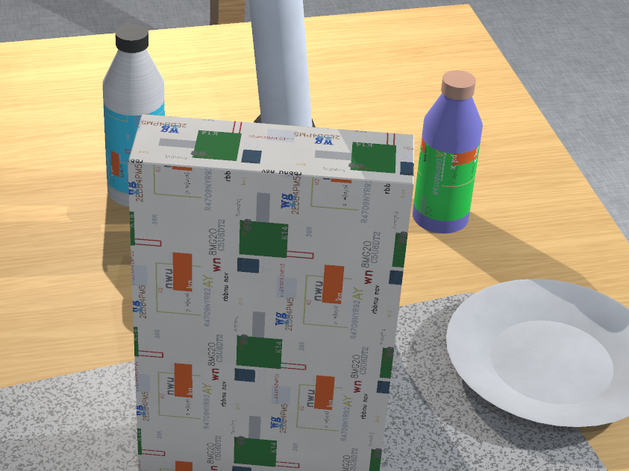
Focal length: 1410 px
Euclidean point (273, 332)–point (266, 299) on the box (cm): 3
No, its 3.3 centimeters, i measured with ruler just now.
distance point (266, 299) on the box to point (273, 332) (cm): 3.3
